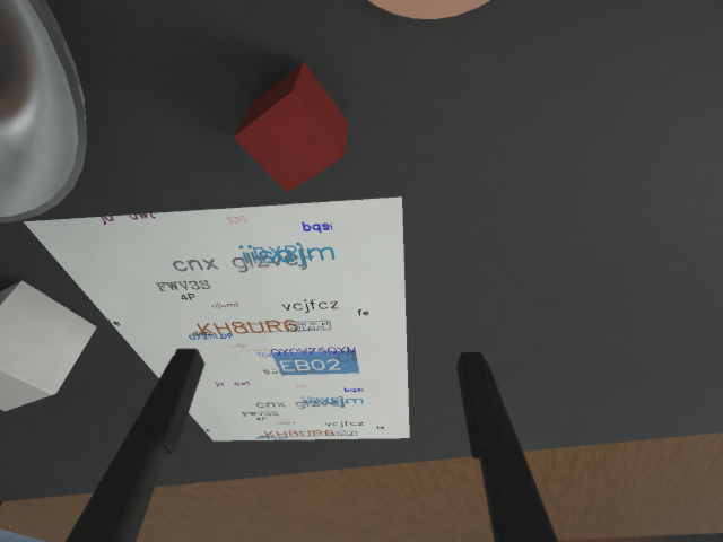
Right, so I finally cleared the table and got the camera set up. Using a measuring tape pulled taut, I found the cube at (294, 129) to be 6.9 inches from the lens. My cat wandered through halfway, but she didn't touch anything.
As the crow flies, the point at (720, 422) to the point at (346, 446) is 16.5 inches.
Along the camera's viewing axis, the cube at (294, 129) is 6.9 inches out.
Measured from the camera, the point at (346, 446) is 20 inches away.
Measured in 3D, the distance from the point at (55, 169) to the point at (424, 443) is 17.9 inches.
